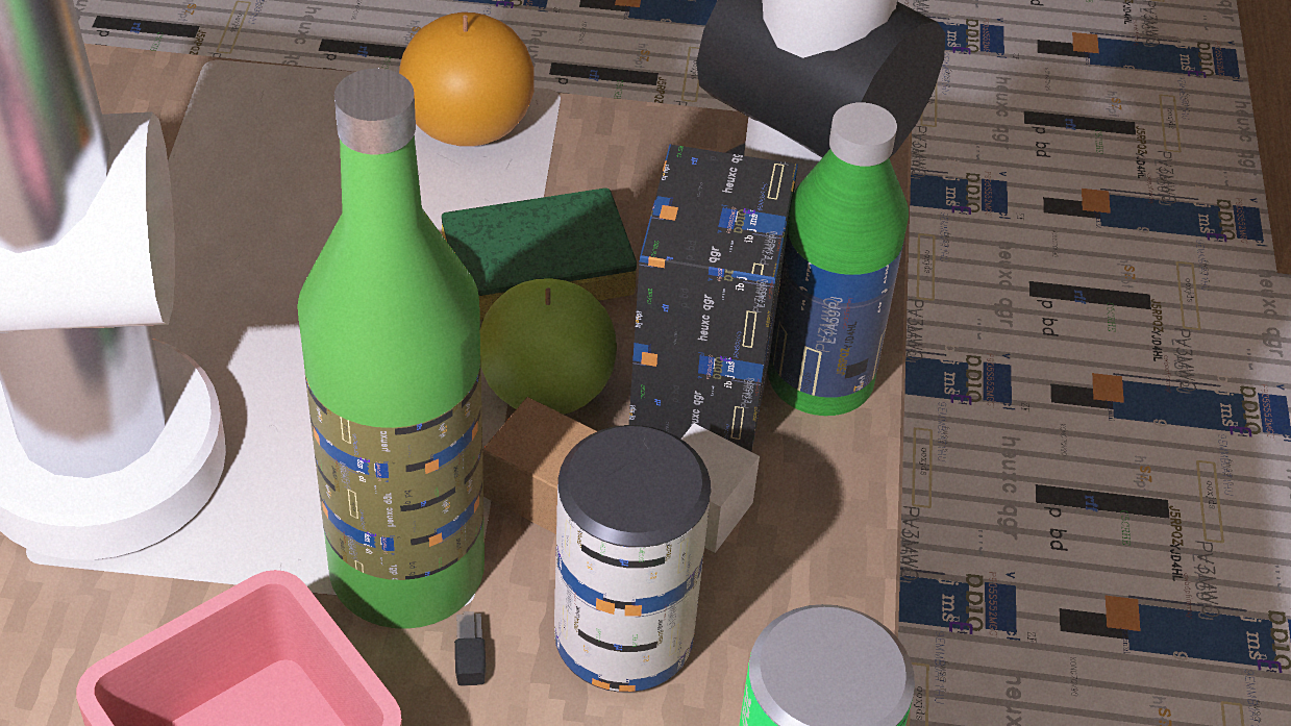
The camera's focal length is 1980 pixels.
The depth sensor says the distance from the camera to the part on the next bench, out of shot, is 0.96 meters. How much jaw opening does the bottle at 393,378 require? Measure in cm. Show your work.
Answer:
Depth ~ 82.4 cm
Edges: (303, 352), (480, 345)
Size in pixels = sqrt((480 - 303)**2 + (352 - 345)**2) = 177 px
Real size = depth * size in pixels / focal length = 82.4 * 177 / 1980 = 7.4 cm
